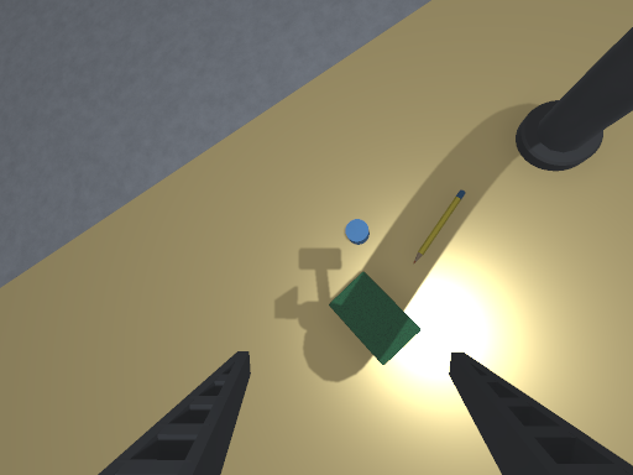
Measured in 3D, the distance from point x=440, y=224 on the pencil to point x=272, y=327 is 0.271 m.
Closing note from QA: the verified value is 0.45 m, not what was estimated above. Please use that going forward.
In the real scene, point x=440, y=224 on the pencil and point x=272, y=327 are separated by 0.45 m, point to point.
